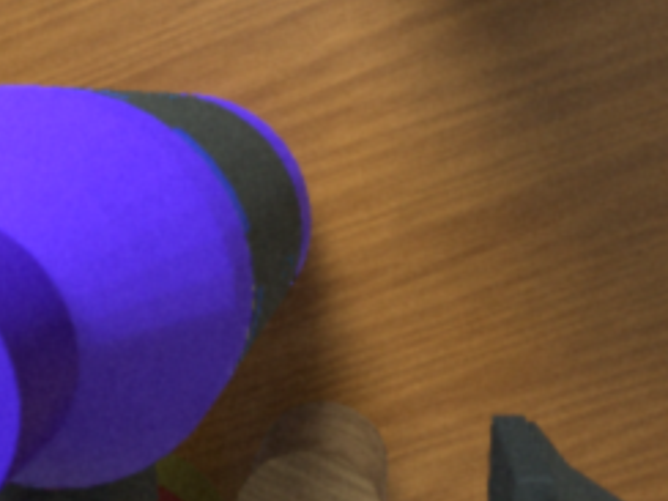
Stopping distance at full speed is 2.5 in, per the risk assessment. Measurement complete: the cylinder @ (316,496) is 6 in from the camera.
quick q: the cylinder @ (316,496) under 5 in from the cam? nope
